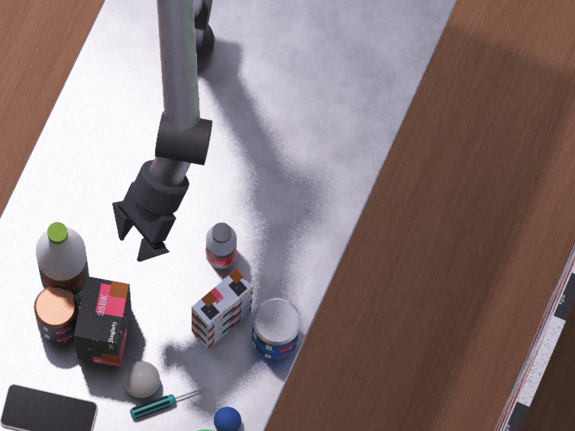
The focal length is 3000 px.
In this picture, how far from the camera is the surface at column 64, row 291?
roughly 4.6m
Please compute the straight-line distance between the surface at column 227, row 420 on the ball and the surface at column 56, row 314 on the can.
roughly 0.3m
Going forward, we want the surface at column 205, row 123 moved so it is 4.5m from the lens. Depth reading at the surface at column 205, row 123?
roughly 4.2m
